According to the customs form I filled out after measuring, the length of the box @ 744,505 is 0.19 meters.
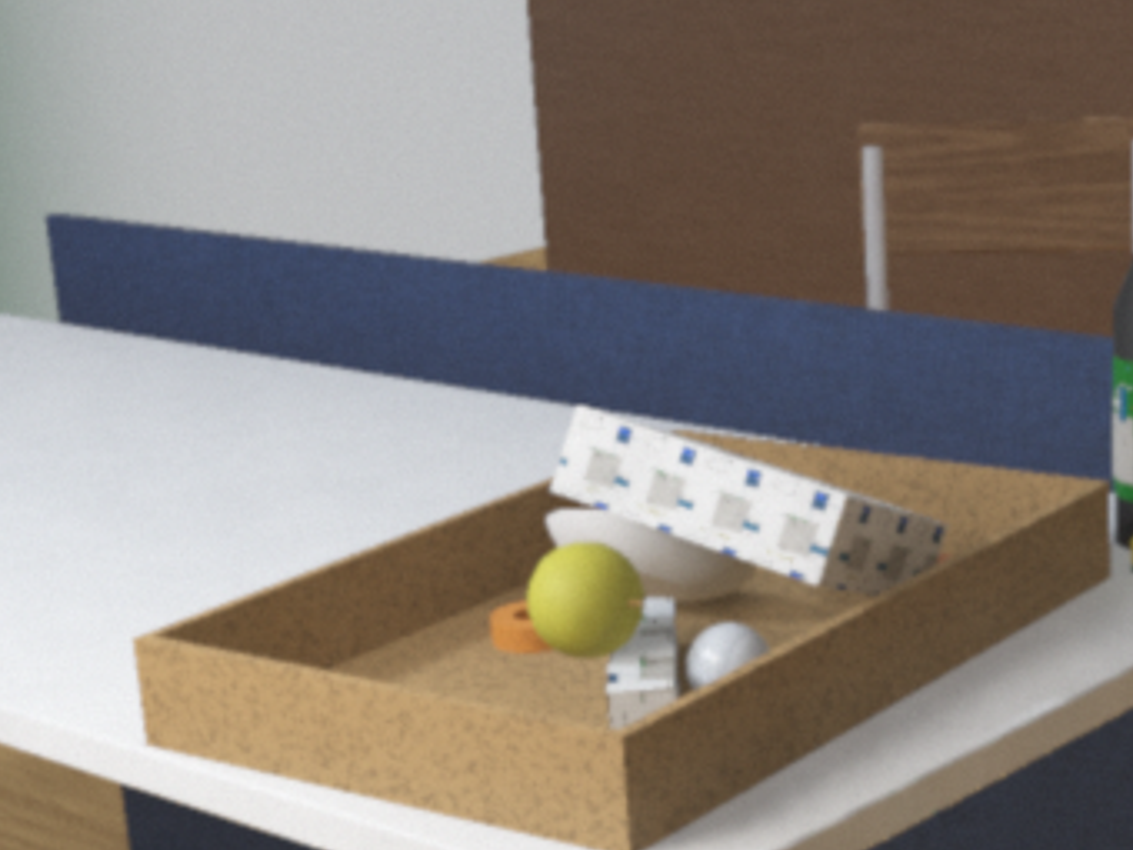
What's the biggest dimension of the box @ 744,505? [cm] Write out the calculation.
True span = 19.0 cm (given)
There's nothing to calculate: the length is 19.0 cm.
